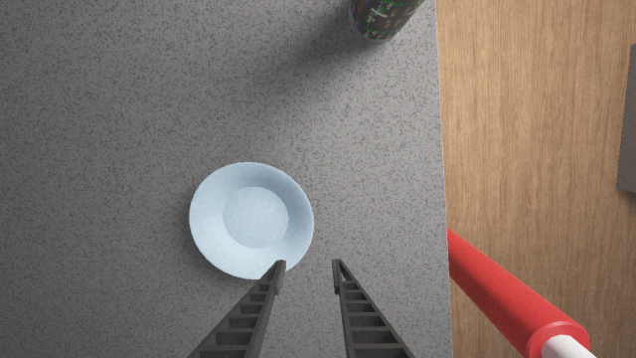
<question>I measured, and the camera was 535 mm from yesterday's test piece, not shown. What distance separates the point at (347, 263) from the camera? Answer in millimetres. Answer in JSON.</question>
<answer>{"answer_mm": 319}</answer>
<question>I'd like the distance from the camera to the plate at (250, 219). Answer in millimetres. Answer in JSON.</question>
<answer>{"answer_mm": 301}</answer>
